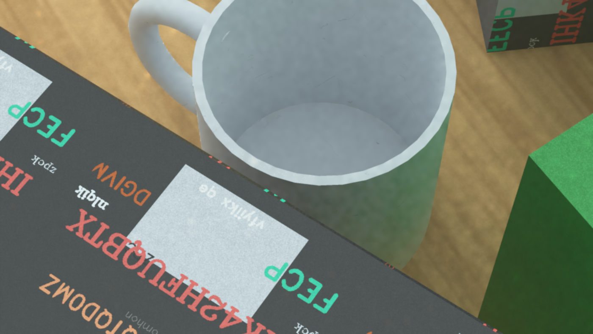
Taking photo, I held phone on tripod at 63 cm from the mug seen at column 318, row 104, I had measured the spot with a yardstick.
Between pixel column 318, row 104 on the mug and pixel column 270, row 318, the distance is 32.8 cm.
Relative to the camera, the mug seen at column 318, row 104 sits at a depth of 63 cm.
